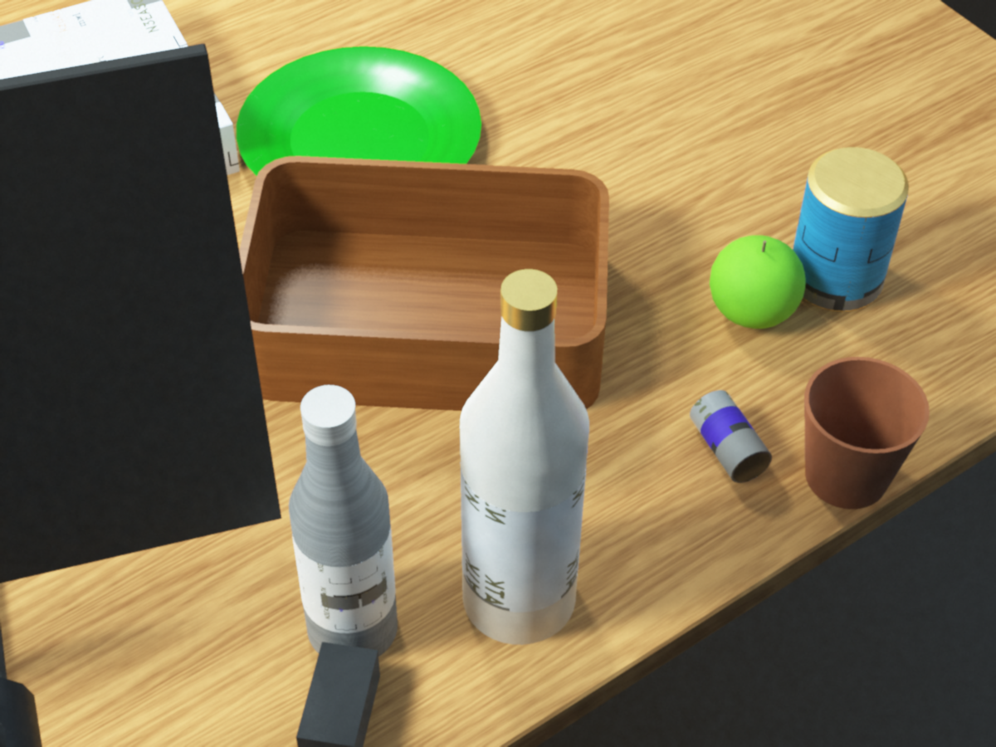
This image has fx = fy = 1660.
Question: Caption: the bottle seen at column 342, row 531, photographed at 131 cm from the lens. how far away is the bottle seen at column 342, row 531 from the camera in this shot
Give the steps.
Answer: Depth = 131.0 cm (given)
Answer: 131.0 cm
